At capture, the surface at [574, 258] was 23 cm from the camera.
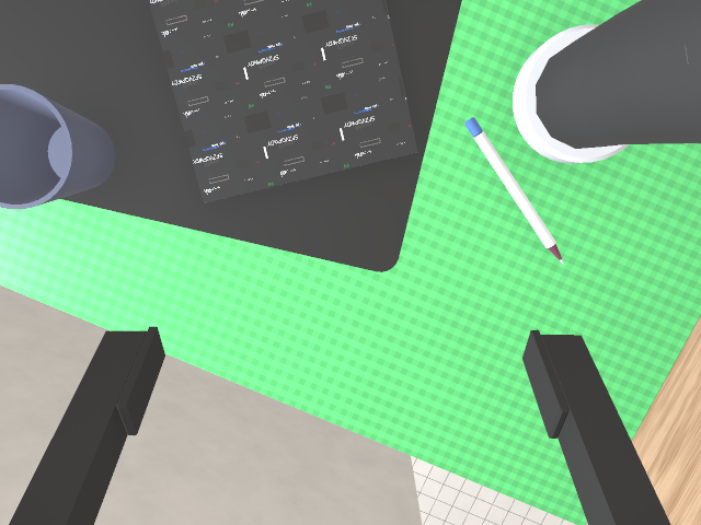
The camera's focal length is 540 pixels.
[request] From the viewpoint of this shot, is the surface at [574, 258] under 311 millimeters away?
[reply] Yes.
